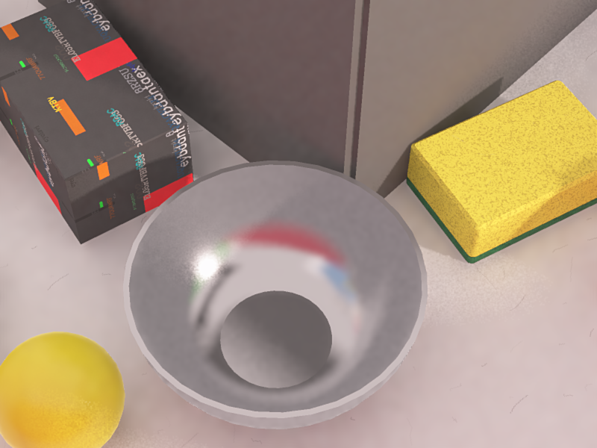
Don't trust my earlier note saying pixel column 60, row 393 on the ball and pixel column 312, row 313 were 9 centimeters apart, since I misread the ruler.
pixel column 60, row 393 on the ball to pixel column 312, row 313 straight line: 15.9 centimeters
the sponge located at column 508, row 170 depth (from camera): 68.4 centimeters
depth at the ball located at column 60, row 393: 56.8 centimeters
